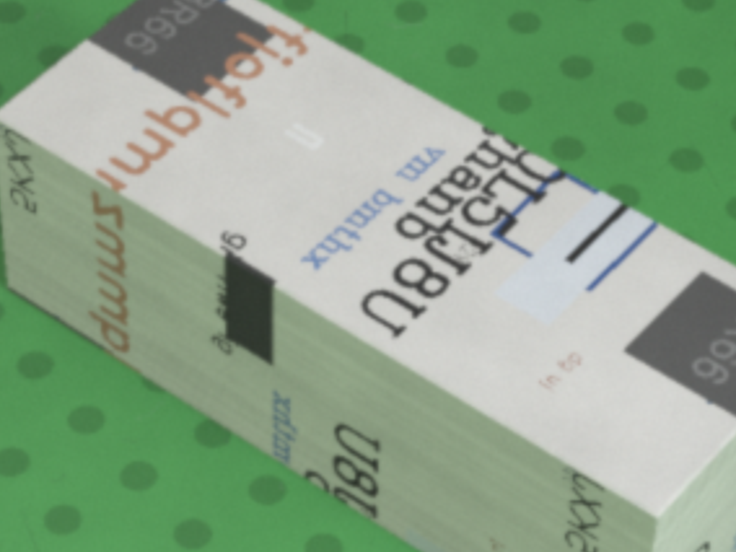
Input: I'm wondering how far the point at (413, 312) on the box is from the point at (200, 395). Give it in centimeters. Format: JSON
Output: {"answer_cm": 8.6}
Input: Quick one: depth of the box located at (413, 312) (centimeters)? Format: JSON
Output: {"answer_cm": 76.5}
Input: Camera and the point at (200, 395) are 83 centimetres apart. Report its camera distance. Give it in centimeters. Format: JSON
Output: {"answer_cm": 83}
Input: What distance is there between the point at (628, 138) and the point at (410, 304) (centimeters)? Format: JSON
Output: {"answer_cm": 16.1}
